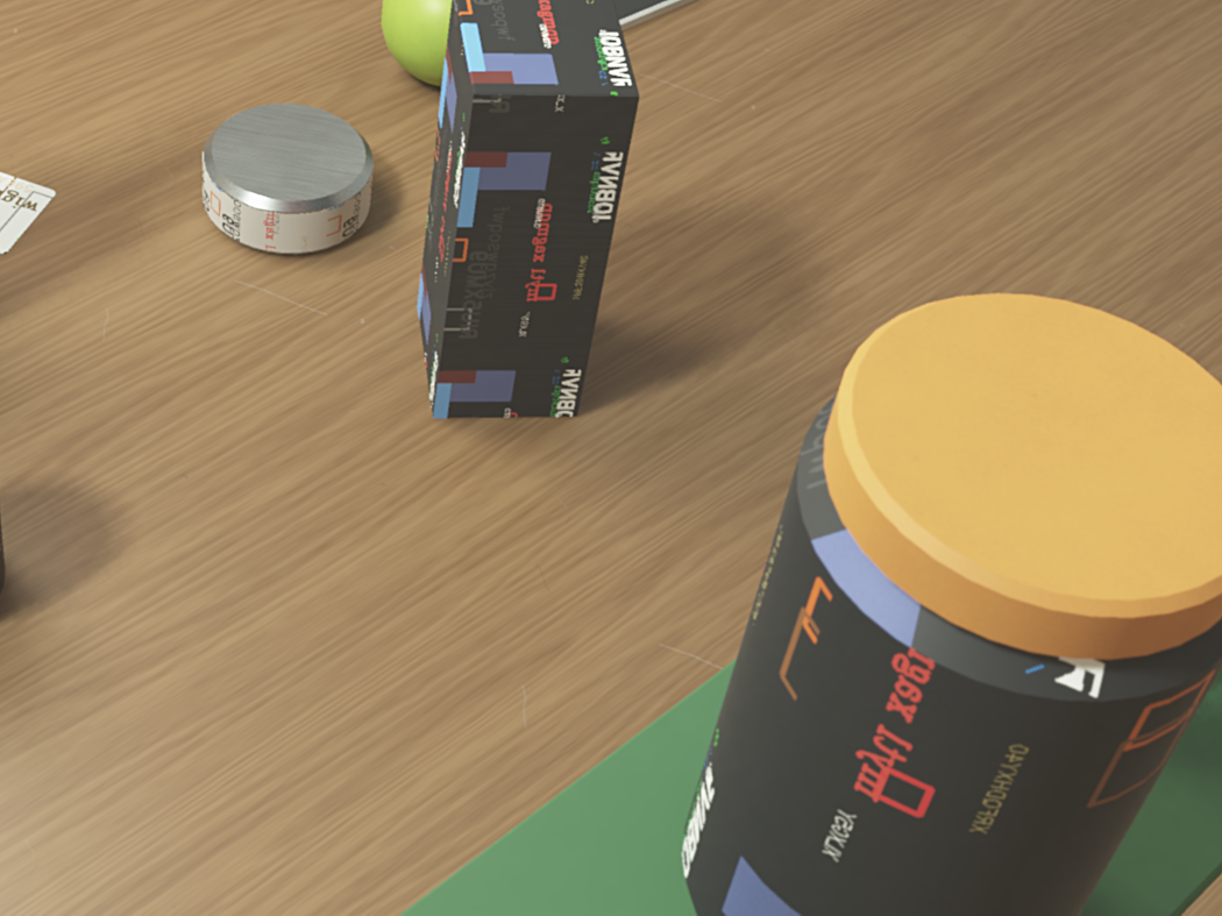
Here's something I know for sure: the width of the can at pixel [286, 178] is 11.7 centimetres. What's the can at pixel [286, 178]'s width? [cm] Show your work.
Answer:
True size = 11.7 cm (as stated)
No estimate is needed, so the answer is 11.7 cm.
